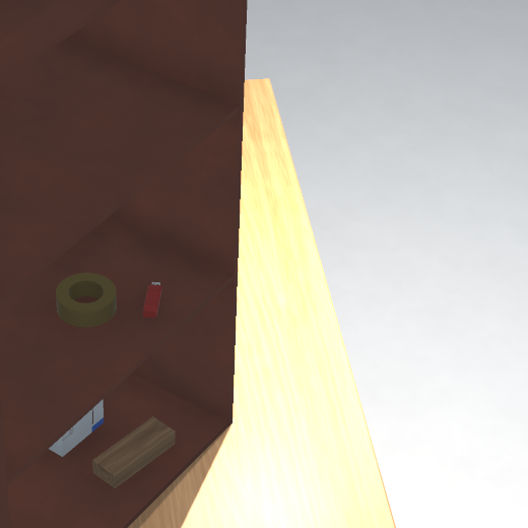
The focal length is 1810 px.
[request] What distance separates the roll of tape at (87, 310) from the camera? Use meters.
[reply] The distance from the camera to the roll of tape at (87, 310) is 1.62 metres.
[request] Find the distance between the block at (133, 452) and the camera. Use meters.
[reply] Measured from the camera, the block at (133, 452) is 1.75 metres away.
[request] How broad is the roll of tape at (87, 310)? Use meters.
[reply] The physical width of the roll of tape at (87, 310) comes out to 0.05 metres.
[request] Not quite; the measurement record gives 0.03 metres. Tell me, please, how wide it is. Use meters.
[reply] Edge to edge, the roll of tape at (87, 310) spans 0.03 metres.
